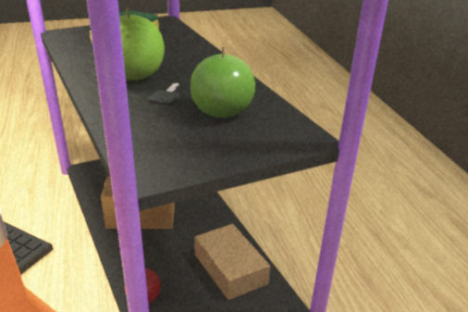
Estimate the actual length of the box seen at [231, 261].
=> 9.5 cm.
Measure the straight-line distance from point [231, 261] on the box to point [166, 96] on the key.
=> 21.7 cm
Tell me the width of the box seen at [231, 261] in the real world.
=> I'd put it at 6.5 cm.
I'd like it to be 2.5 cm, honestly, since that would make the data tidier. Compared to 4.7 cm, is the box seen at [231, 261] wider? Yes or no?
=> yes
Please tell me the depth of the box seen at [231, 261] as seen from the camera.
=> Roughly 61.9 cm from the viewpoint.
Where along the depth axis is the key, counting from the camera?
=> I'd say 53.5 cm.
